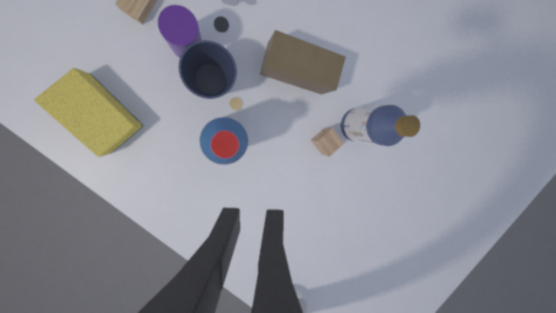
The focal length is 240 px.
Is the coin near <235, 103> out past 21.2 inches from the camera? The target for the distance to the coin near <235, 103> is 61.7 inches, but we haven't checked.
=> No.
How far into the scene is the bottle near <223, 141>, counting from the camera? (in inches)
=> 10.4 inches.
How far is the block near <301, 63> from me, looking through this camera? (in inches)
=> 14.5 inches.
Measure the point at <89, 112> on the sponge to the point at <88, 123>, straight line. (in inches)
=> 0.6 inches.
